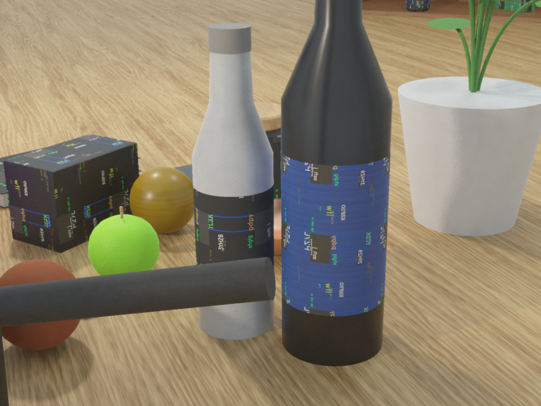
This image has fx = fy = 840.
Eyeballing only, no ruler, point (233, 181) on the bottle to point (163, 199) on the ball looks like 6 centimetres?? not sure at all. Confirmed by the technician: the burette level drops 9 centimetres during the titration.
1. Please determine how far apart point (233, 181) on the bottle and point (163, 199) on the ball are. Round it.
22 centimetres
